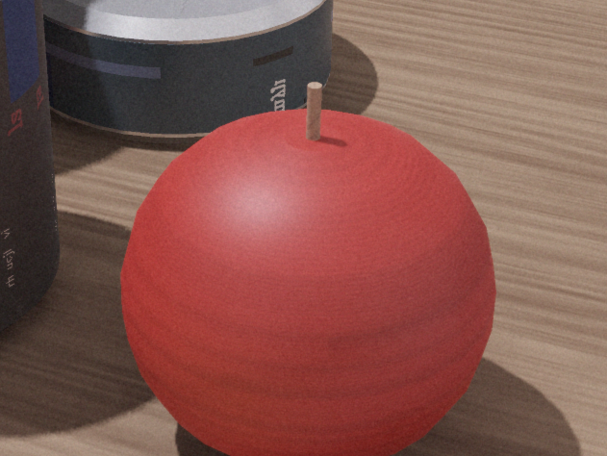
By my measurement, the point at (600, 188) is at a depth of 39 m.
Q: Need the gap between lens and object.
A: It looks closer to 39 cm, so I'd double-check that 39 m.
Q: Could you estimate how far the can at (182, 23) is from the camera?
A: Approx. 38.5 cm.
